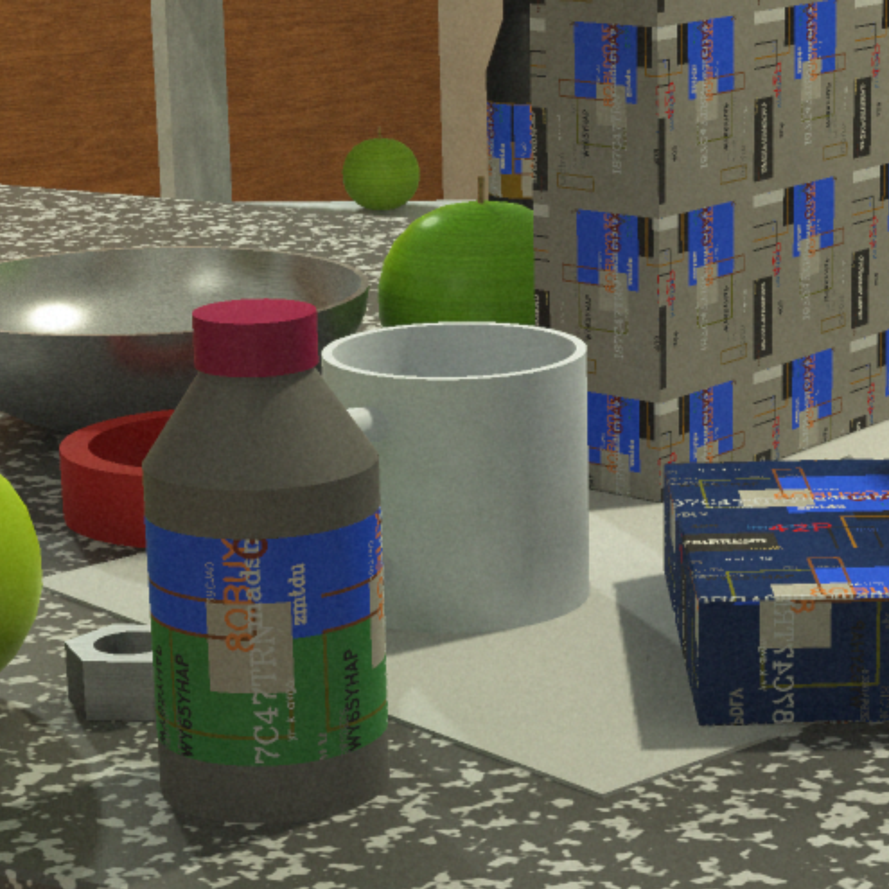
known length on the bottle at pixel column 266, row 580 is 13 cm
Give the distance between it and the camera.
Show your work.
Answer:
Physical size = 13.0 cm (given)
Endpoints: (253, 298), (276, 820)
Apparent size = √((276 − 253)² + (820 − 298)²) = 523 px
Focal length ≈ 2950 px
Distance from the camera = focal length × physical size / apparent size = 2950 × 13.0 / 523 = 73.3 cm
